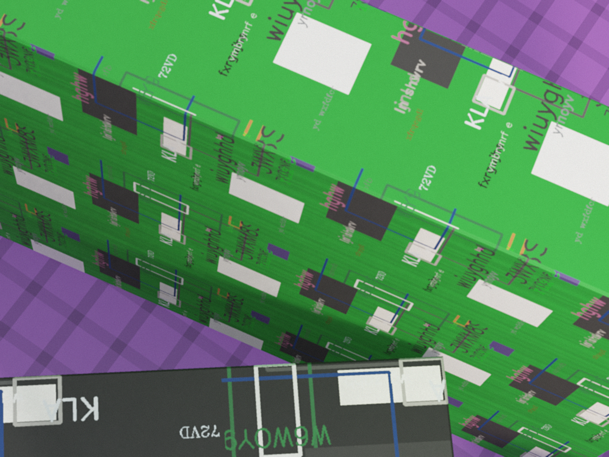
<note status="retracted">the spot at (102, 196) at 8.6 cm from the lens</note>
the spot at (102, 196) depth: 47.3 cm
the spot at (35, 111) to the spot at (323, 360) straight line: 16.8 cm
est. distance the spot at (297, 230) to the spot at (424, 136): 5.9 cm
